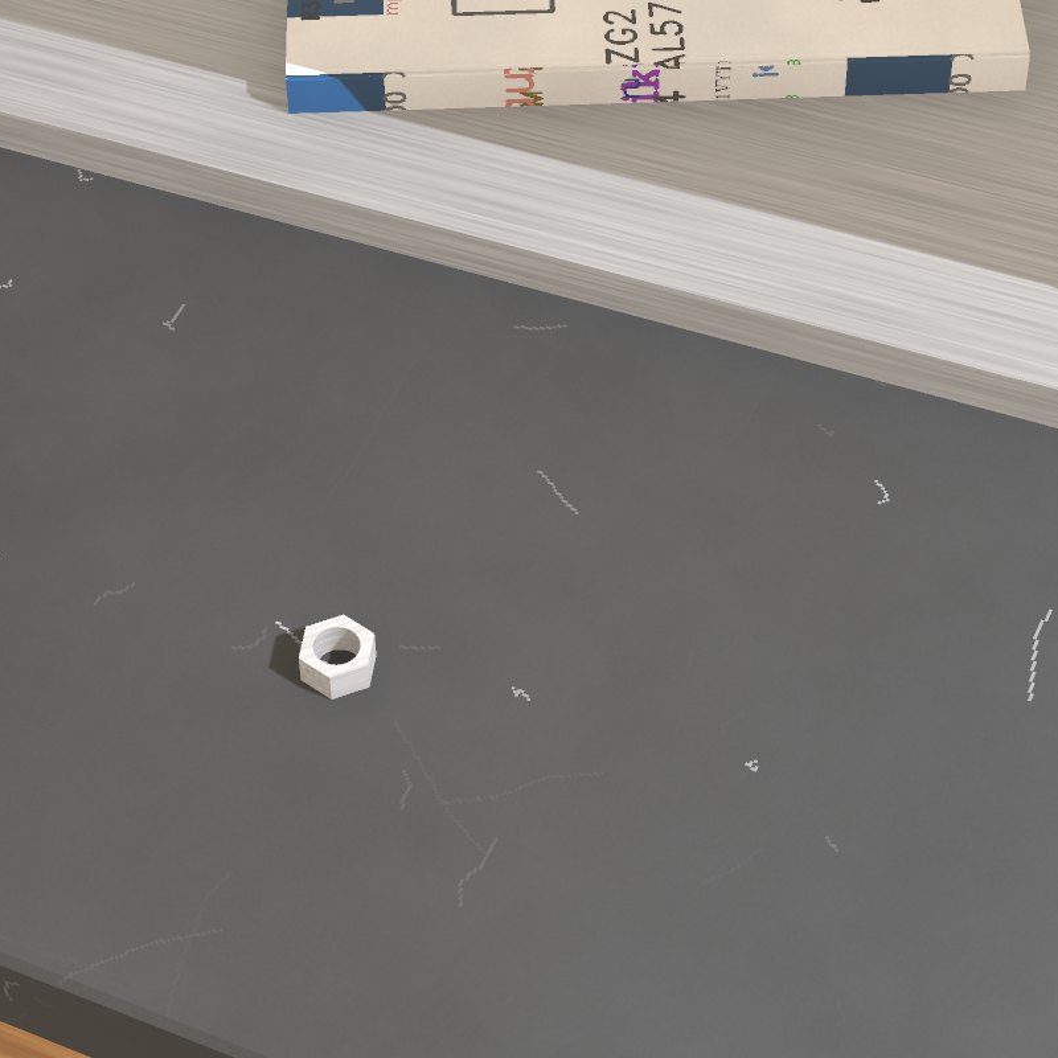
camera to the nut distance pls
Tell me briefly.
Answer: Along the camera's viewing axis, the nut is 74.5 centimeters out.
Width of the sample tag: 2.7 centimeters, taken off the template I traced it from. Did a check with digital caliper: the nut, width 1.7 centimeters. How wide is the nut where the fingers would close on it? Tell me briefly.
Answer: For the nut, the width is 1.7 centimeters.
